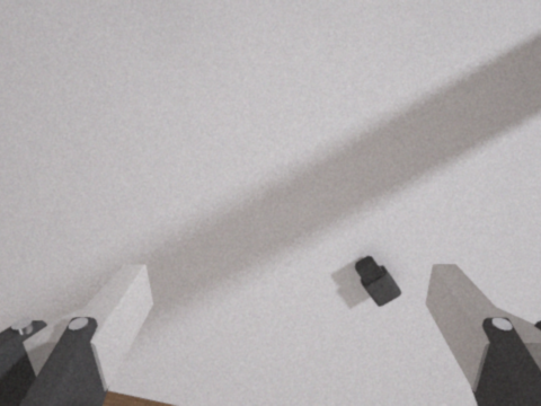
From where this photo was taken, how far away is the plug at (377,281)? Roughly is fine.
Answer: 0.25 m
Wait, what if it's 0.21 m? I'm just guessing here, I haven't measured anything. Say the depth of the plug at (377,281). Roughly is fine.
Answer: 0.25 m
